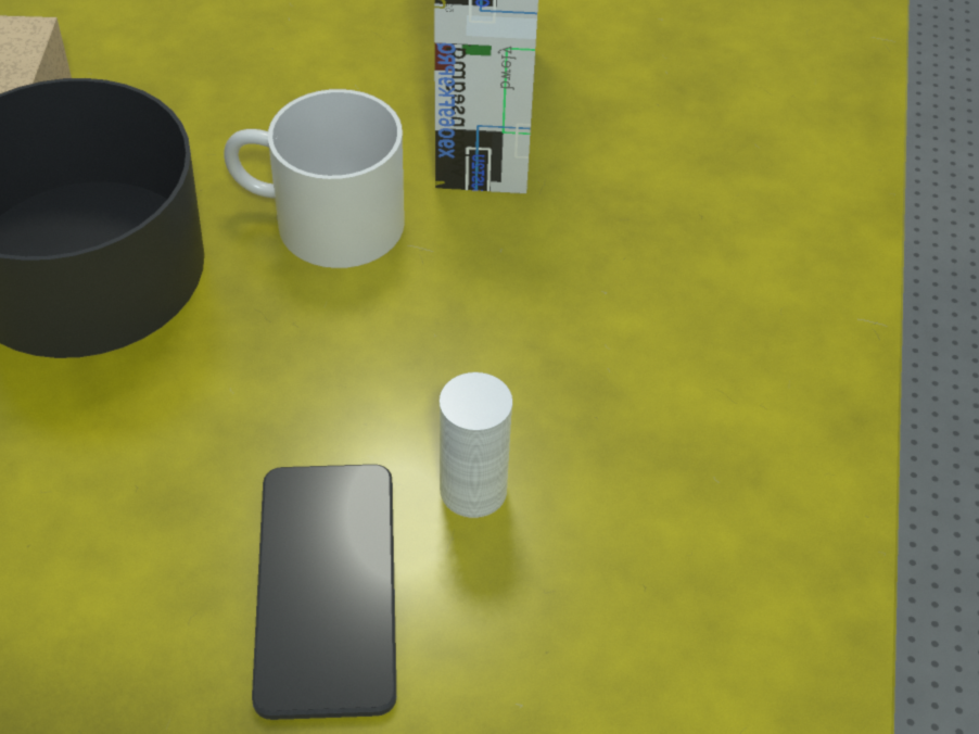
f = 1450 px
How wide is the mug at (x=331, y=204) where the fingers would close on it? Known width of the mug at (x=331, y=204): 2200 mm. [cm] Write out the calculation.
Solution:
2200 mm can't be right, so I'll go by the picture.
Depth ≈ 98.1 cm
Edges: (277, 212), (402, 141)
Size in pixels = √((402 - 277)² + (212 - 141)²) = 144 px
True size = depth · size in pixels / focal length = 98.1 · 144 / 1450 = 9.7 cm
